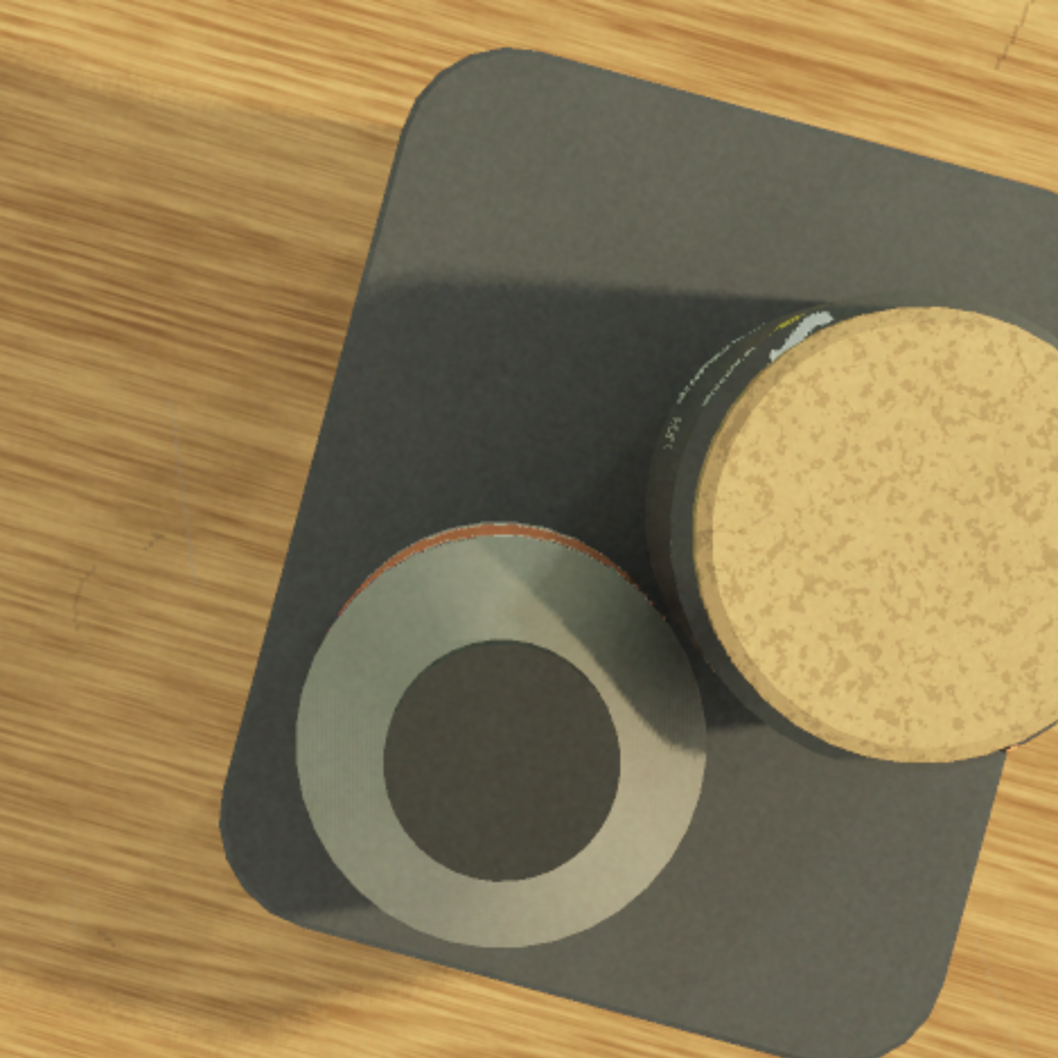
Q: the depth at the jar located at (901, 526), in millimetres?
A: 655mm
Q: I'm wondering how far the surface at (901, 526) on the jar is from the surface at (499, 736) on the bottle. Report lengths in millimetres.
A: 58mm
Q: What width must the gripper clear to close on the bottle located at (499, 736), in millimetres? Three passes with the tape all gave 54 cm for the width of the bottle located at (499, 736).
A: 54 cm can't be right. It looks like about 54mm.
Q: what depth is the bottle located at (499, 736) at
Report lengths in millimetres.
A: 667mm
